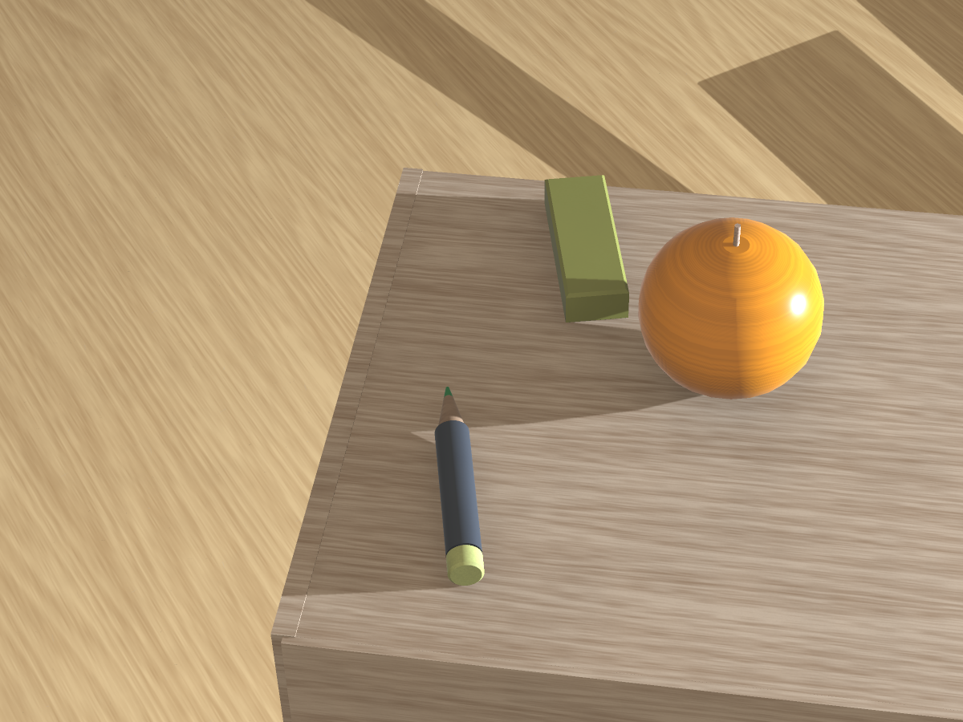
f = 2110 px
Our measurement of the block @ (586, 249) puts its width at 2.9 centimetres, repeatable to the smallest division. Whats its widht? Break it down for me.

Actual span ≈ 2.9 cm (given)
Answer: 2.9 cm
